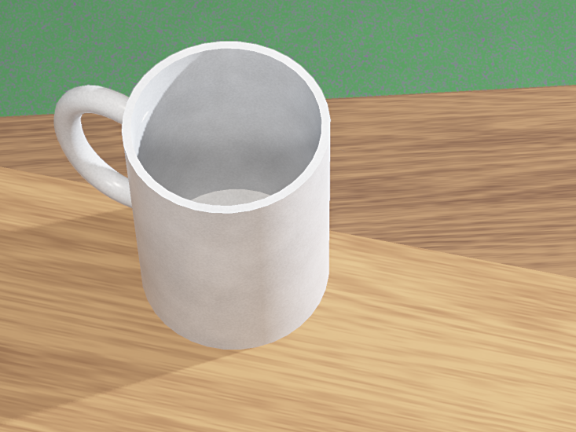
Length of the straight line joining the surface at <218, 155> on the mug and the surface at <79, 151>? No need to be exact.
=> The distance is about 5 cm.
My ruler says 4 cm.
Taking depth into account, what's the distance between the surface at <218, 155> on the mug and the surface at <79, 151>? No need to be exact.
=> It comes to 4 cm.
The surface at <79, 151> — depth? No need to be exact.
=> That's 60 cm.
